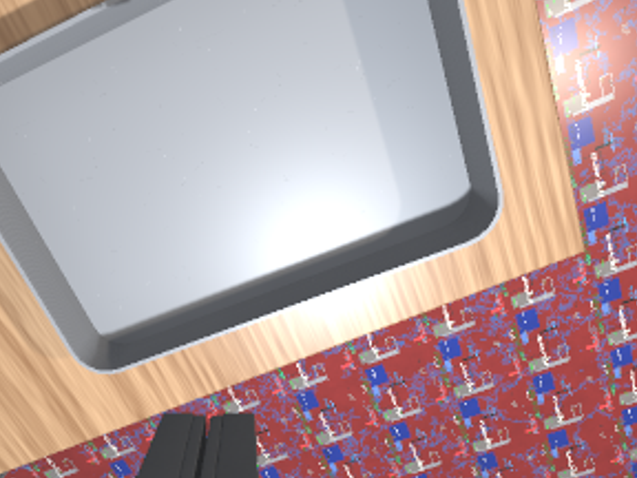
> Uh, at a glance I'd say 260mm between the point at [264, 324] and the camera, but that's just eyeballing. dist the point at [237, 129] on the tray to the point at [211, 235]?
70mm.
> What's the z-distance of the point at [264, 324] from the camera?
338mm.
